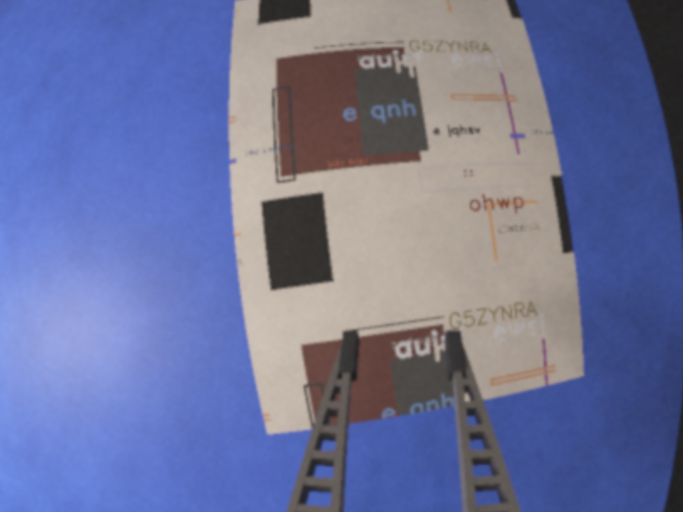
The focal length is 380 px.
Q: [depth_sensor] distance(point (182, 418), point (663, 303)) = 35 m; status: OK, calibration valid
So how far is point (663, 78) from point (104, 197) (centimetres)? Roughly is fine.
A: 160 cm.
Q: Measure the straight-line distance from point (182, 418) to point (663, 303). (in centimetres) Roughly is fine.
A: About 35 cm, going by the photo. Is 35 m a typo?
